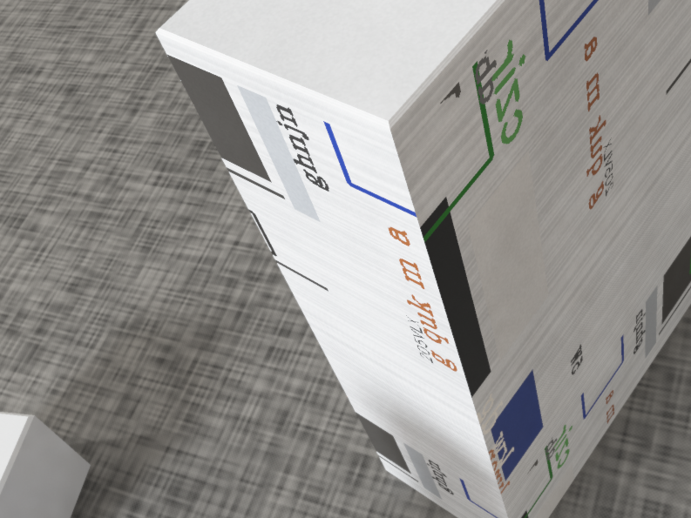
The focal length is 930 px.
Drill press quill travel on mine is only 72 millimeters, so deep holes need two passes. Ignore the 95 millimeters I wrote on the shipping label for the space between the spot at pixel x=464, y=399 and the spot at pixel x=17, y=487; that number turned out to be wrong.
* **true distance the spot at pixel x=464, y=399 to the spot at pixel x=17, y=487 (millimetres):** 189
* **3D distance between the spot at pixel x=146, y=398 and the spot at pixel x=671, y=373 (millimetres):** 209
